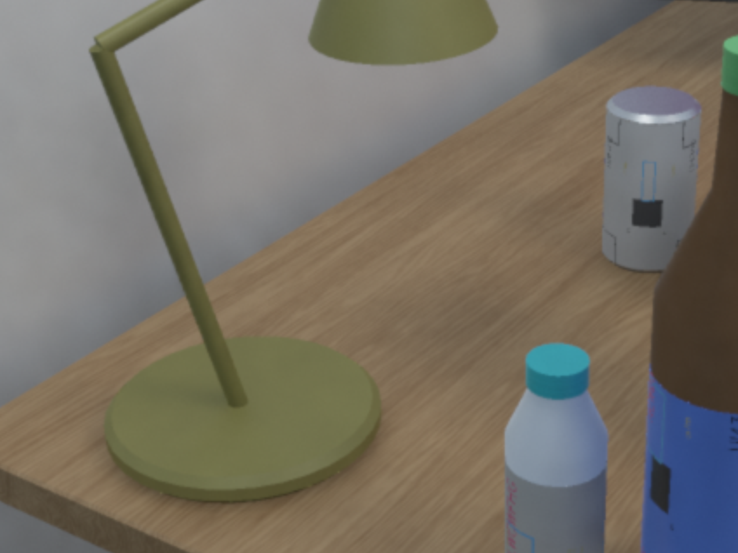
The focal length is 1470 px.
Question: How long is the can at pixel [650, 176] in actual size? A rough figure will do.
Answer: Roughly 5 inches at its longest.

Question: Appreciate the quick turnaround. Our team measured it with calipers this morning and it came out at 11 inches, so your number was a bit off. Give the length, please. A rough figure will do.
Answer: 11 inches end to end.

